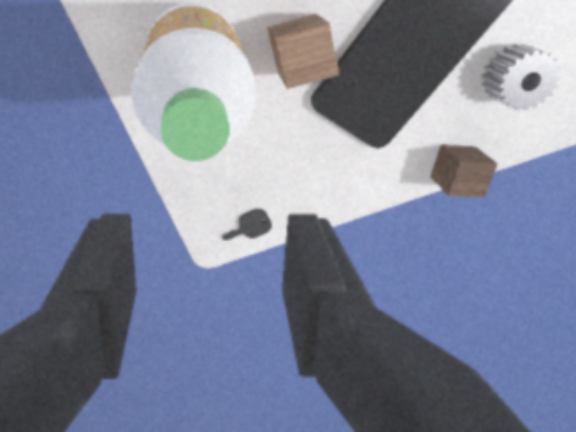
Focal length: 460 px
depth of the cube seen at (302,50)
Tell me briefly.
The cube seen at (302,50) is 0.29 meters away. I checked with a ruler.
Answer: It's 0.29 meters.
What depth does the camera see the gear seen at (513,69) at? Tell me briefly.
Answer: Depth: 0.342 meters.
